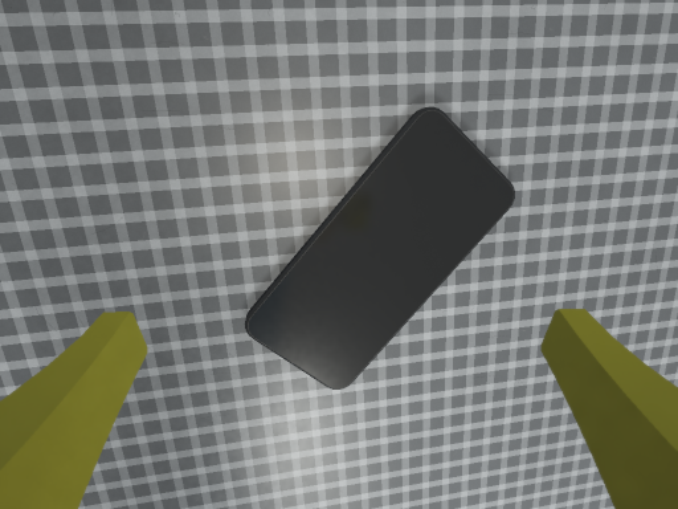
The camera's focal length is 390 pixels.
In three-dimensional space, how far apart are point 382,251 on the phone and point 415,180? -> 4 centimeters
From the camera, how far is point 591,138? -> 21.2 centimeters
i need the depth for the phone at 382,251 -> 20.3 centimeters
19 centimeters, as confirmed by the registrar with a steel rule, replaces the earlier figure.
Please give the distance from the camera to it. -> 19 centimeters
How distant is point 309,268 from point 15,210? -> 13 centimeters
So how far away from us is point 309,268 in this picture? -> 18.7 centimeters
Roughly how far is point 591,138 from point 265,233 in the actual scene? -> 17.3 centimeters
